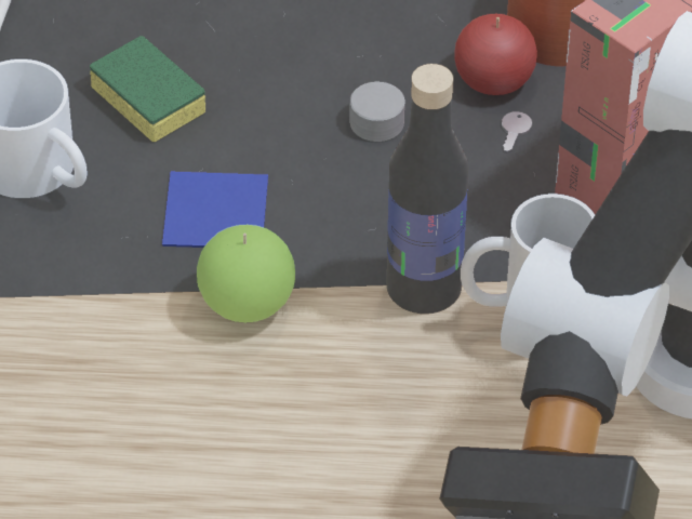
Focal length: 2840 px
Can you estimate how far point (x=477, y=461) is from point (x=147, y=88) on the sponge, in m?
0.55 m.

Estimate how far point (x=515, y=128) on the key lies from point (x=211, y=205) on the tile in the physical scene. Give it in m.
0.26 m.

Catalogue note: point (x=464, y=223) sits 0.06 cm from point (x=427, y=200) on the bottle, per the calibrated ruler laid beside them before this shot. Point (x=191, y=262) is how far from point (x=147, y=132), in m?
0.14 m.

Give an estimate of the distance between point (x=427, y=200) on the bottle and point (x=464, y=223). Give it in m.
Roughly 0.06 m. The 0.06 cm figure must have the wrong number or unit.

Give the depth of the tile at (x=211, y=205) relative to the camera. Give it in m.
2.3 m.

